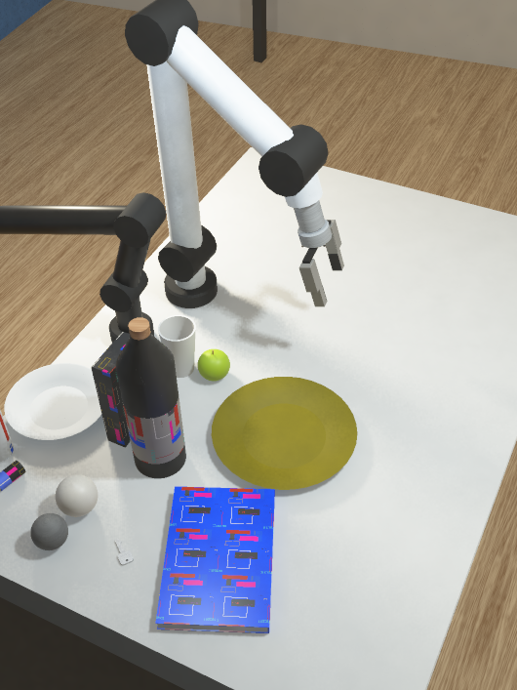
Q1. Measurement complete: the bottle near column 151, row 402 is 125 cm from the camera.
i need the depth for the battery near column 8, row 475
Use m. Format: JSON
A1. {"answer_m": 1.364}

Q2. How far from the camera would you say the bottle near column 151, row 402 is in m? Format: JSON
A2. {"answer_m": 1.25}

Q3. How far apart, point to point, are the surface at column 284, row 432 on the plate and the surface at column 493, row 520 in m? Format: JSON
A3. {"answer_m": 1.158}

